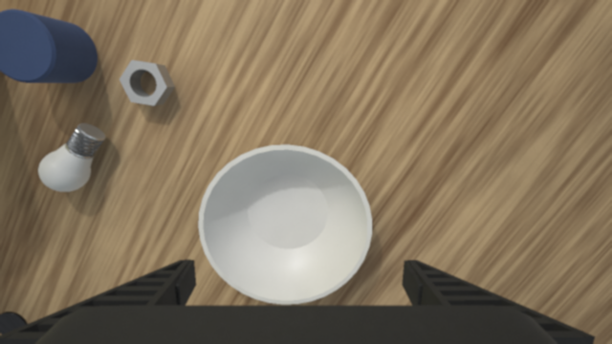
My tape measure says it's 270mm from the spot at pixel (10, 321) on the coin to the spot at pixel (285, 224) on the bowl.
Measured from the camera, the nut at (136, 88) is 235mm away.
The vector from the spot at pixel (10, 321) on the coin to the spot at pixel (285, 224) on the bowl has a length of 270mm.
